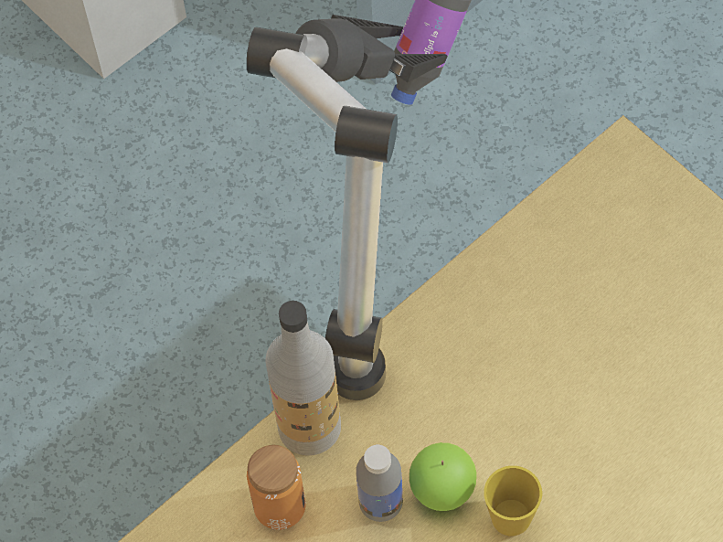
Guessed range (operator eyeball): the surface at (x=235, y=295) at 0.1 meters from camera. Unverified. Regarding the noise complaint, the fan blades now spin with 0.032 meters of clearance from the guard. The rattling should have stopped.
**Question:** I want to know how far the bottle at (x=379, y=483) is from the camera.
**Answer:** Estimated at 2.3 meters.

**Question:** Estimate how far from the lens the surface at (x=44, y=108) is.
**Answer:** Roughly 3.4 meters from the viewpoint.

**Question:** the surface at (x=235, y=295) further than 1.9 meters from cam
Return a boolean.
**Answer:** true

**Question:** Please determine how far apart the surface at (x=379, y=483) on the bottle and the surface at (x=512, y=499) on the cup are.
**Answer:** I'd say 0.2 meters.

